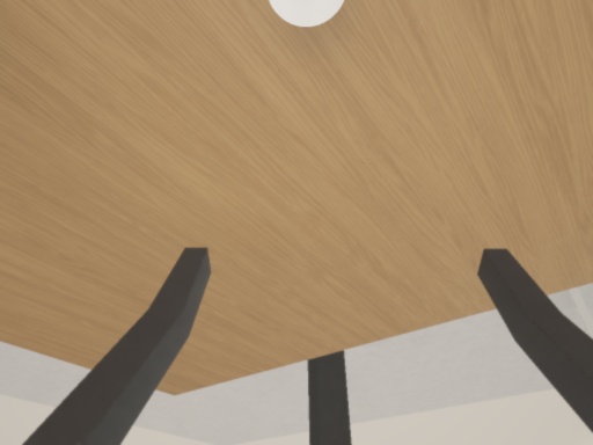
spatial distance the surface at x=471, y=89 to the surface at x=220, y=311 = 51 cm
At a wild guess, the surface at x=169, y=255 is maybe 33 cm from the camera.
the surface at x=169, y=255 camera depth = 57 cm
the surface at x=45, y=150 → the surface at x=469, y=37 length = 41 cm
